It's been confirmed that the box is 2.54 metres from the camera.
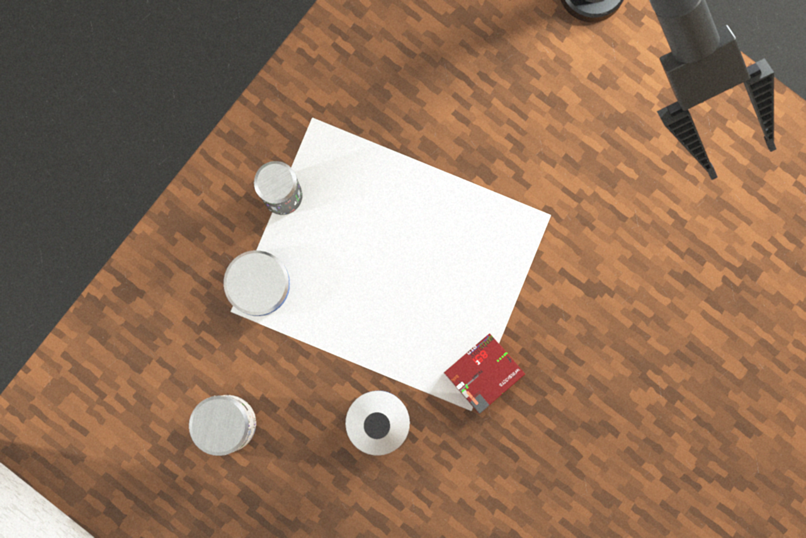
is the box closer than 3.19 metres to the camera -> Yes
